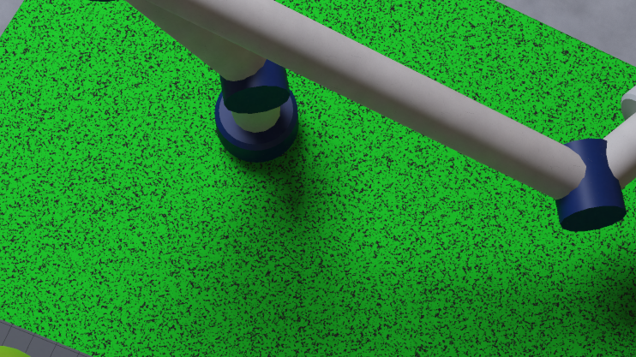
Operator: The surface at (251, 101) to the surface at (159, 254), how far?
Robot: 17 centimeters
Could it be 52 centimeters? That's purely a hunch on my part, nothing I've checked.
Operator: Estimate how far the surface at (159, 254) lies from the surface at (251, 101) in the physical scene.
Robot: 17 centimeters
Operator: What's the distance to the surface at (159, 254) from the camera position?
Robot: 210 centimeters
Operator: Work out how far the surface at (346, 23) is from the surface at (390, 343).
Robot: 30 centimeters
